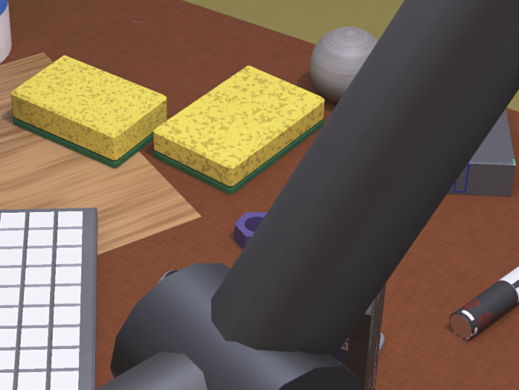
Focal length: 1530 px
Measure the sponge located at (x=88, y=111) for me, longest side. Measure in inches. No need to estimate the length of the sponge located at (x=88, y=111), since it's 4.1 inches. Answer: 4.1 inches.
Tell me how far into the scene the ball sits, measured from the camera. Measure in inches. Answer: 43.7 inches.
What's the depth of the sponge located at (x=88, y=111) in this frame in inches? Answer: 42.9 inches.
